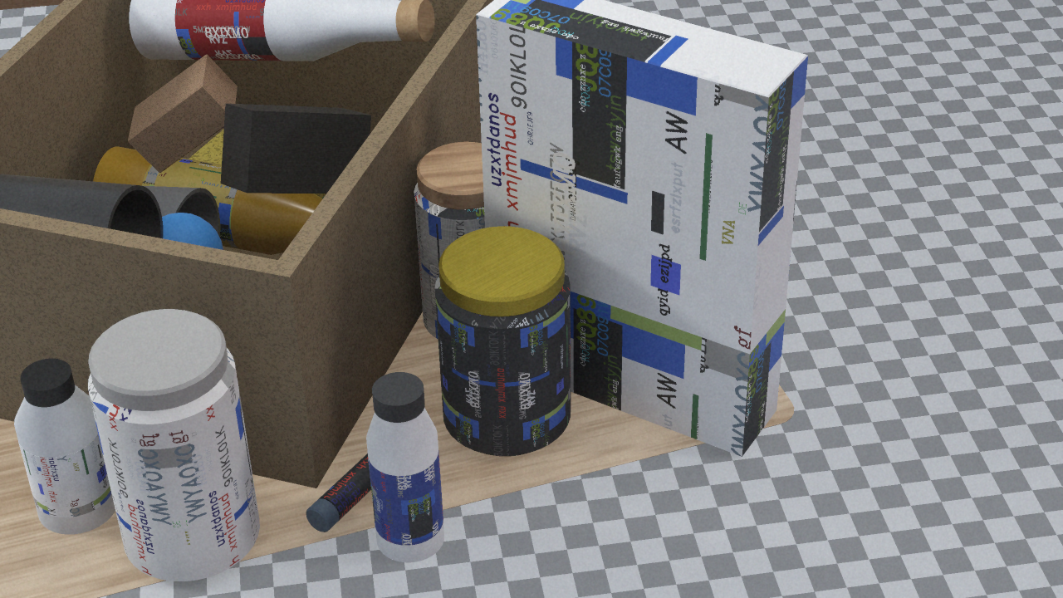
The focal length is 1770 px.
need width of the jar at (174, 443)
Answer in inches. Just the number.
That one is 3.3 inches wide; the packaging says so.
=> 3.3
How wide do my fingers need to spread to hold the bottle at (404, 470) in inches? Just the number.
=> 1.6
